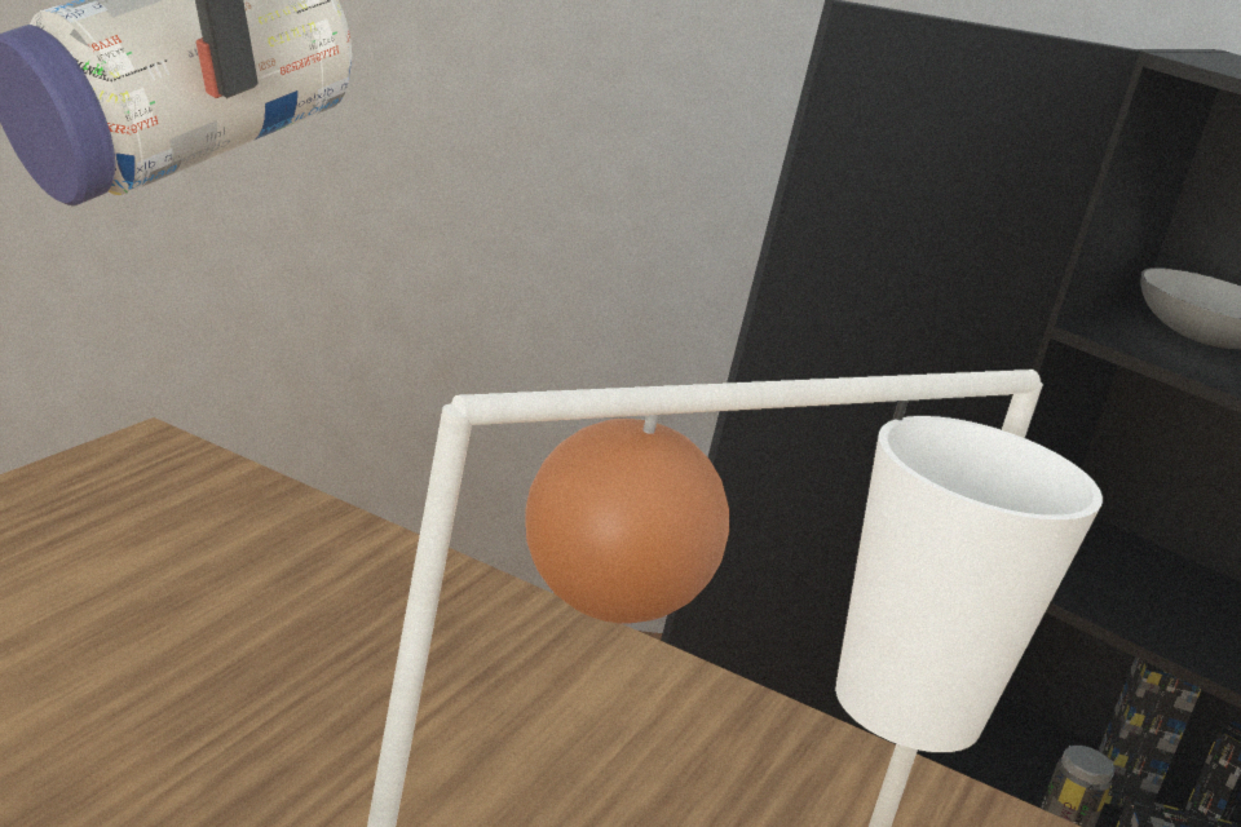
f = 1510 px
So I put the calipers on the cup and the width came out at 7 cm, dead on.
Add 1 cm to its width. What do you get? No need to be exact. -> That comes to 8 cm.
